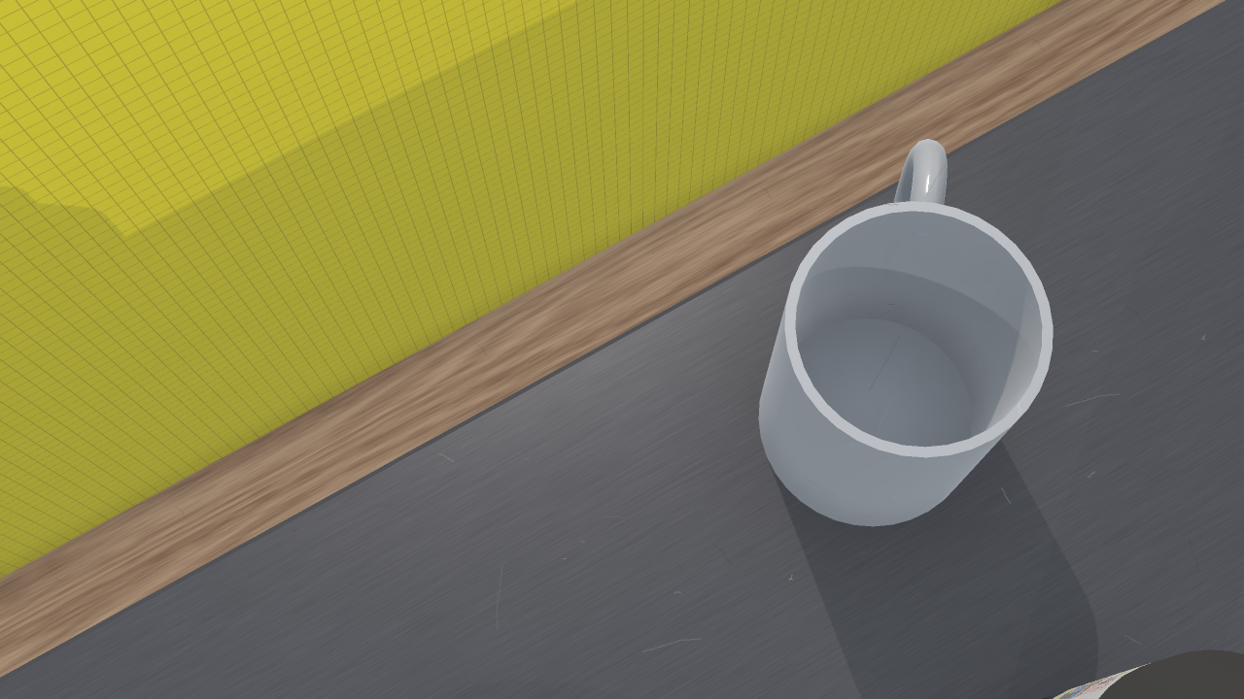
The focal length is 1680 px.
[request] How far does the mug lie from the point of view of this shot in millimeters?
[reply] approx. 576 mm
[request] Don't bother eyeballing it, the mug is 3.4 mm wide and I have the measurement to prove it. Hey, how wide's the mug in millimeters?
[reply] Roughly 74 mm. The 3.4 mm figure must have the wrong number or unit.
